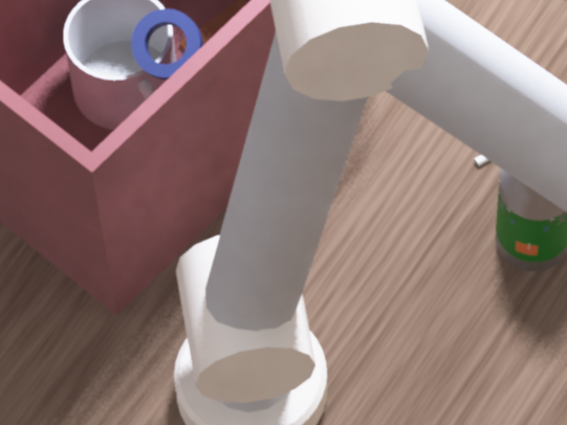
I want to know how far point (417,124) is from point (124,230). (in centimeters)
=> 28 centimeters
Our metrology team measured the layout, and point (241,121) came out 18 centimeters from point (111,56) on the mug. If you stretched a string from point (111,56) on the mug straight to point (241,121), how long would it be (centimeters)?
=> 18 centimeters
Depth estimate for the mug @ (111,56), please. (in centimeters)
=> 228 centimeters
